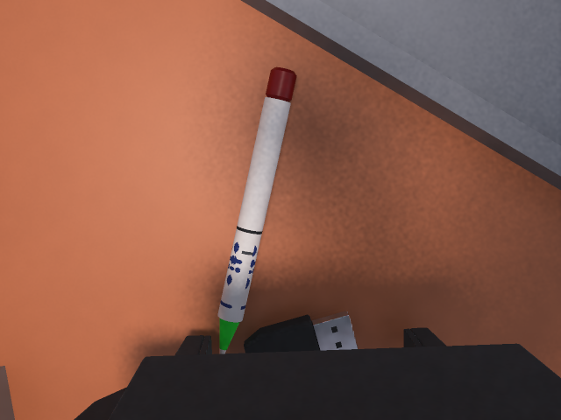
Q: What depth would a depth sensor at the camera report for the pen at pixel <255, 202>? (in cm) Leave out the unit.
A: 15.7
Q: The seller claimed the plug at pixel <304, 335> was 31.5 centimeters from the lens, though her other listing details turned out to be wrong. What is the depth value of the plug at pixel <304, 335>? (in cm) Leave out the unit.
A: 16.2
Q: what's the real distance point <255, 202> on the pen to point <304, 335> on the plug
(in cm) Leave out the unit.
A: 4.4
